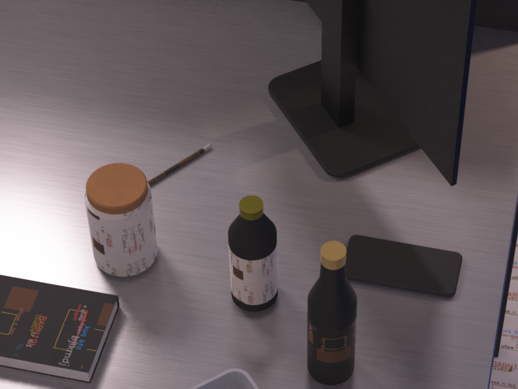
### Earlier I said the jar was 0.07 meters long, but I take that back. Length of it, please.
around 0.16 meters

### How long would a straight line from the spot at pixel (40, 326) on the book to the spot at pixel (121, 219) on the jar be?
around 0.17 meters

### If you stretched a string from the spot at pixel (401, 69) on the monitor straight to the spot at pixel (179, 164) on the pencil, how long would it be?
around 0.37 meters

